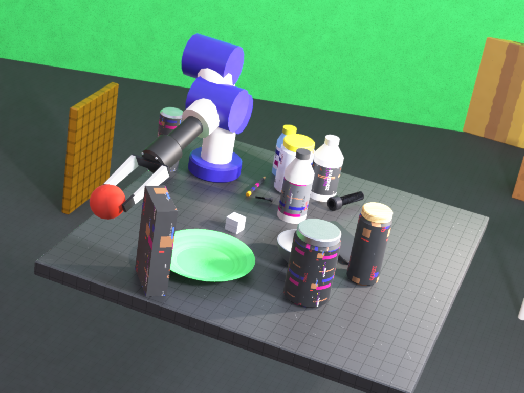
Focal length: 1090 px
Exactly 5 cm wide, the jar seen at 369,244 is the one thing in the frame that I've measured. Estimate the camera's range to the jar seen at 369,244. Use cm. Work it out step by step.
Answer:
True span ≈ 5.0 cm (from the question)
Edge pixels: (353, 240), (385, 247)
Apparent span = √((385 - 353)² + (247 - 240)²) = 33 px
Distance from the camera = focal length × true span / apparent span = 1090 × 5.0 / 33 = 165.2 cm
